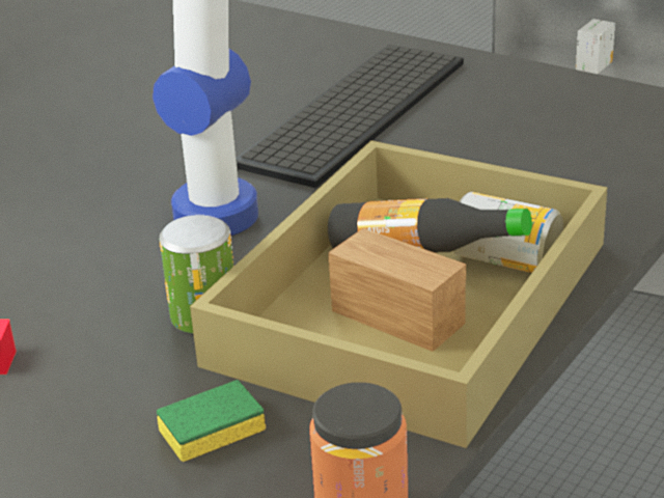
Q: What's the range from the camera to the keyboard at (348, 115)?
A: 177 cm
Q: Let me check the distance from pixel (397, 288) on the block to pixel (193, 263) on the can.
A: 21 cm
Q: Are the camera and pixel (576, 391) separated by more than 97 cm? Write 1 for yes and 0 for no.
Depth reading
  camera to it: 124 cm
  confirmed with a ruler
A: 1
